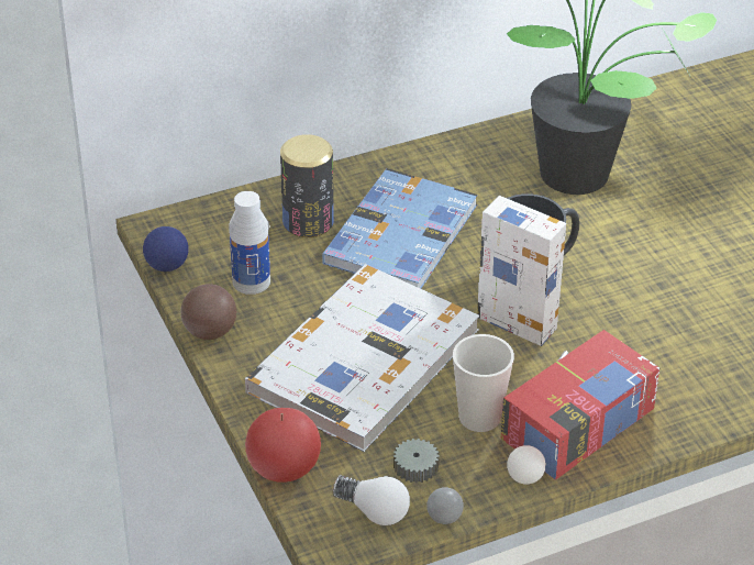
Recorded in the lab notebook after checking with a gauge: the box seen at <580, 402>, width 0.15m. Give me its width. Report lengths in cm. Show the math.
True size = 15.0 cm (given)
There's nothing to calculate: the width is 15.0 cm.
